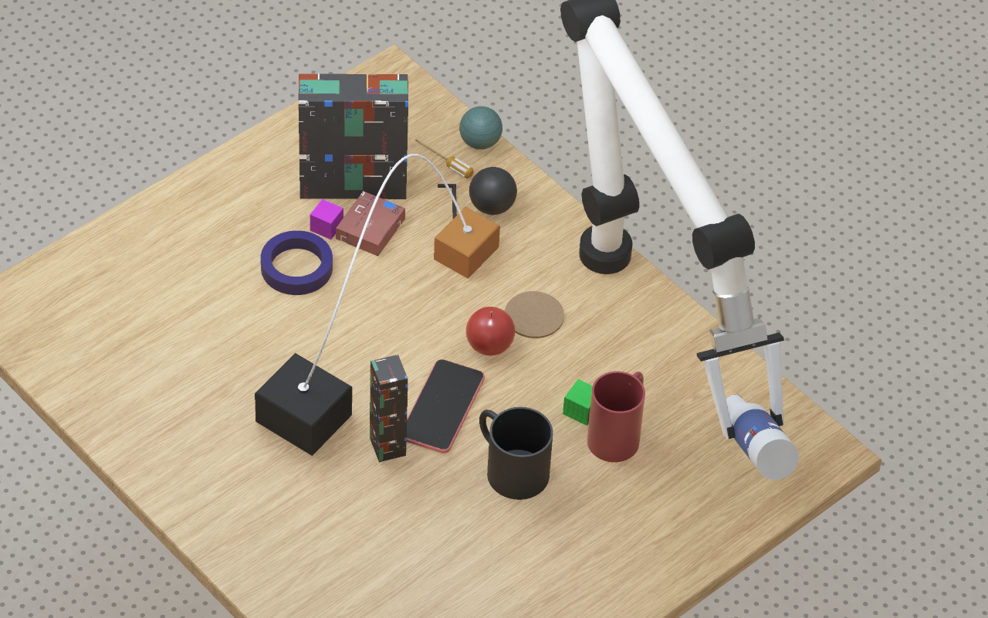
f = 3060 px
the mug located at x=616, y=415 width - 7 cm
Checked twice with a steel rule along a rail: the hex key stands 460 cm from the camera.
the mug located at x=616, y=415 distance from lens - 421 cm
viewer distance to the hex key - 460 cm
